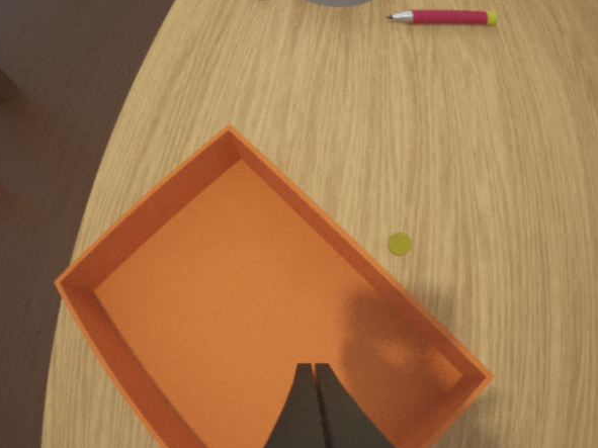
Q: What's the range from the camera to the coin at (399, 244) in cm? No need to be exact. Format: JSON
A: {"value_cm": 28}
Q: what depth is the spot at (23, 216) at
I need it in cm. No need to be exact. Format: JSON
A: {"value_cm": 125}
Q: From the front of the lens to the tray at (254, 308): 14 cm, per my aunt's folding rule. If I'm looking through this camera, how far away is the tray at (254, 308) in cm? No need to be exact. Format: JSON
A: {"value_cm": 14}
